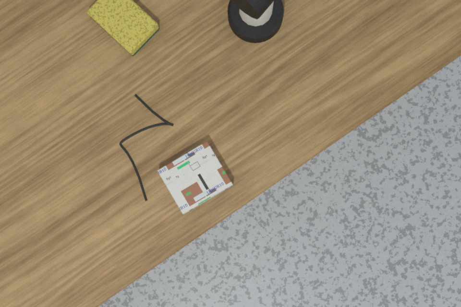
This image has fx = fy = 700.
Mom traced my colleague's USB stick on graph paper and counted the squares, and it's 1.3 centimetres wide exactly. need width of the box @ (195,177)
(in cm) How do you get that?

Distance ≈ 100.7 cm
Edges: (170, 192), (219, 163)
Span in the image = √((219 − 170)² + (192 − 163)²) = 57 px
Actual span = distance × span in the image / focal length = 100.7 × 57 / 700 = 8.2 cm
